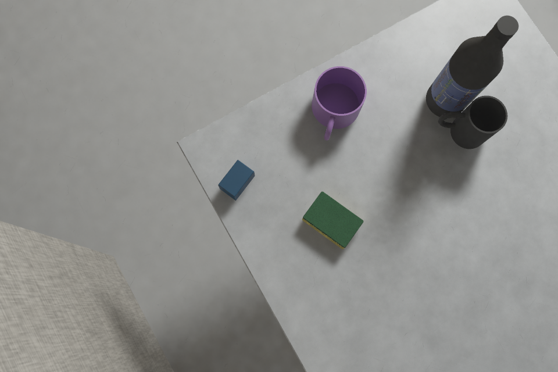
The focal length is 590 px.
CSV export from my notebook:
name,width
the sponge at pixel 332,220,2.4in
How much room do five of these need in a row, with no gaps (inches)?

12in

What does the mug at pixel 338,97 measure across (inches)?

4.2in

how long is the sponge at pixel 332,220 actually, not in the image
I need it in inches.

3.5in

